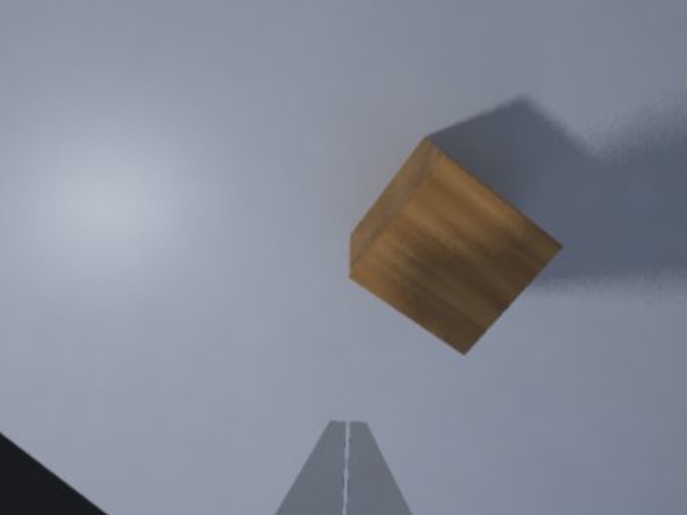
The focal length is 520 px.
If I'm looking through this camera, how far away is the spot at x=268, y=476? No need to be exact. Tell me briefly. Approximately 0.23 m.
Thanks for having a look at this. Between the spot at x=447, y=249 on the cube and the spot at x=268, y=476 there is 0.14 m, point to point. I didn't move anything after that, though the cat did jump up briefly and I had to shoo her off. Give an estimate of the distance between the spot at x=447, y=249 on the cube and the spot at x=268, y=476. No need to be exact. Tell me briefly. I get 0.14 m.
